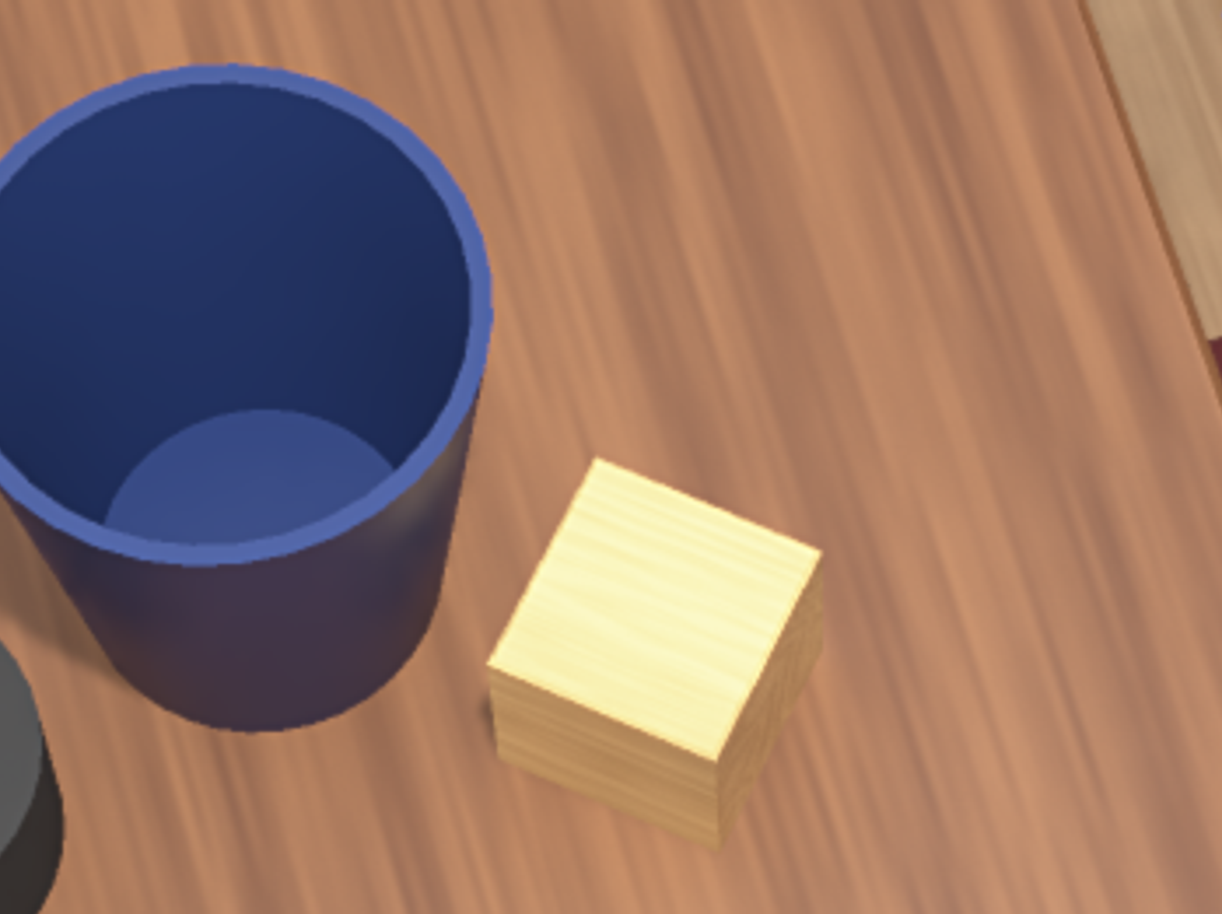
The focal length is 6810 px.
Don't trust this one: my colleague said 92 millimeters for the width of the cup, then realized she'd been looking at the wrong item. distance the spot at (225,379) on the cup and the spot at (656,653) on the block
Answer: 88 millimeters.
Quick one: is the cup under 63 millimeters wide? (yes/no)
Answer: No.
